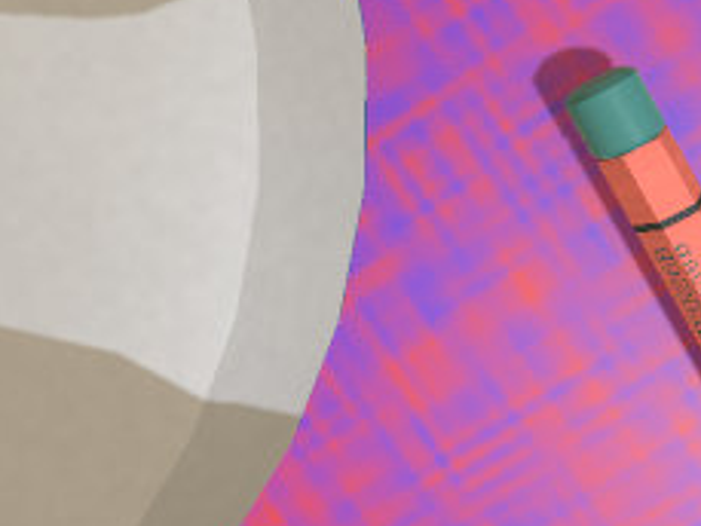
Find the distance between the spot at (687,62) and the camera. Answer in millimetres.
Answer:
Roughly 159 mm from the viewpoint.
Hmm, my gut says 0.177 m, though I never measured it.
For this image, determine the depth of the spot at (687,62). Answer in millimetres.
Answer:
159 mm.
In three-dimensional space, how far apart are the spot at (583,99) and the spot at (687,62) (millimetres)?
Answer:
It's about 19 mm.
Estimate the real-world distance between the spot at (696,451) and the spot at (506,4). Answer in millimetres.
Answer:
Just about 73 mm.
